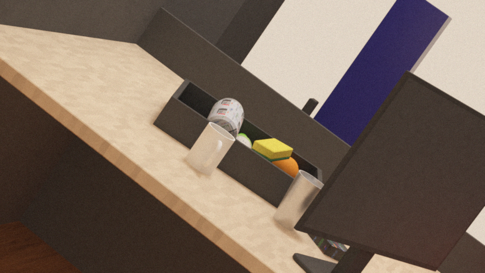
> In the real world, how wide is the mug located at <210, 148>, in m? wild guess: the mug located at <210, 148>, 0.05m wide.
0.06m.
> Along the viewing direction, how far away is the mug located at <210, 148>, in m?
2.35m.
